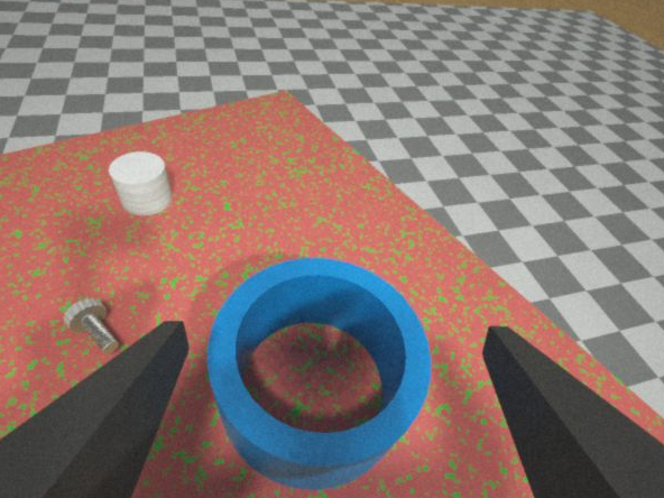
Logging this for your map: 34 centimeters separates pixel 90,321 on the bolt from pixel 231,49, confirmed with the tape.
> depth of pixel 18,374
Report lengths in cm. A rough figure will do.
around 17 centimeters
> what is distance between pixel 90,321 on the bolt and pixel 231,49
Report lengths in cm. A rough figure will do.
34 centimeters
